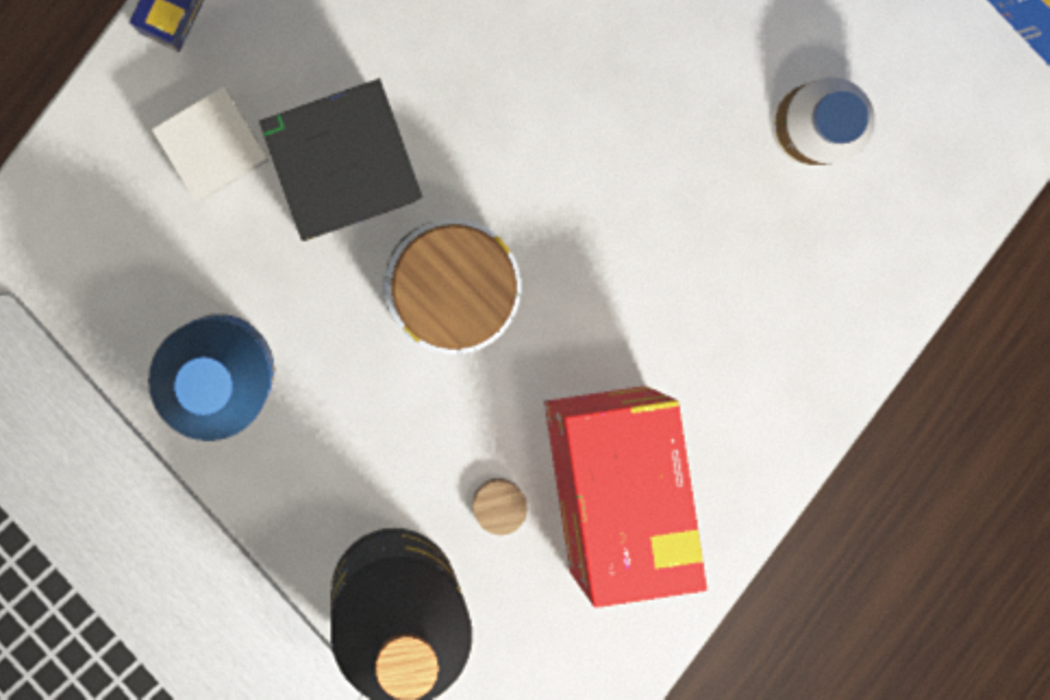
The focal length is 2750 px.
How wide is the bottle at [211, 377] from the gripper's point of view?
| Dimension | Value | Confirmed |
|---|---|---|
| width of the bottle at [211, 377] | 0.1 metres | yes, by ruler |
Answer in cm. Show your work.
True size = 10.0 cm (your figure)
Answer: 10.0 cm
